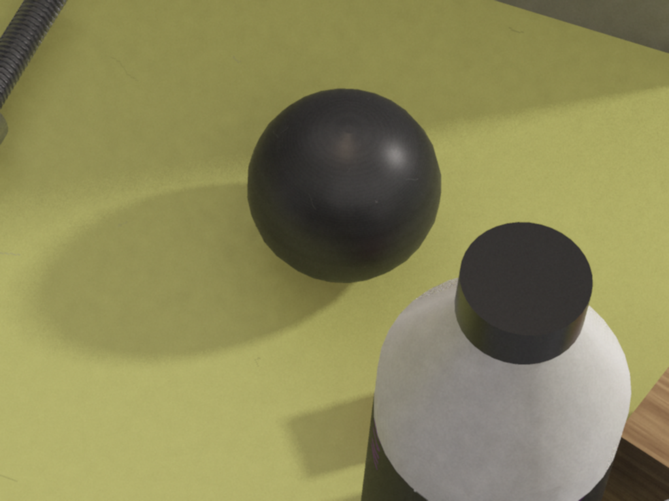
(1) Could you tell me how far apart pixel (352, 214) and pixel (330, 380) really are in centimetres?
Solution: Straight line: 5.4 centimeters.
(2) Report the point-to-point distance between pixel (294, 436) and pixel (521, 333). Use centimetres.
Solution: Roughly 16.9 centimeters in a straight line.
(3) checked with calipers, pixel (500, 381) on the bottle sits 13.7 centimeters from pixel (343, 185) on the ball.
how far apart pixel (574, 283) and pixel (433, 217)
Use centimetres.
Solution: Straight line: 15.7 centimeters.
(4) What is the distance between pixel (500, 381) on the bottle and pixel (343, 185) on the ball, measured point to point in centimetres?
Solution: 13.7 centimeters
